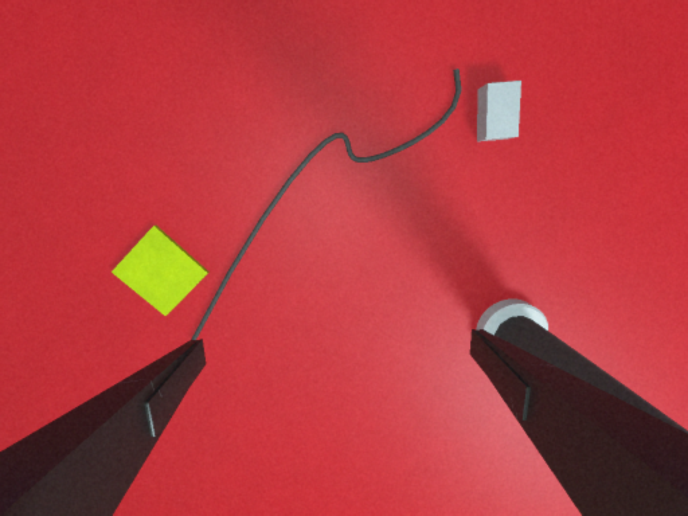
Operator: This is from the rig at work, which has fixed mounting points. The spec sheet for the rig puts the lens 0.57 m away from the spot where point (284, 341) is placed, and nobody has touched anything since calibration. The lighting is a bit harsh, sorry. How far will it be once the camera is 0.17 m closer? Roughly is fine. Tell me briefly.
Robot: That would be 0.4 m.
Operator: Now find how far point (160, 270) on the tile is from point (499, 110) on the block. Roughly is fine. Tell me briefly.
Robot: 0.59 m
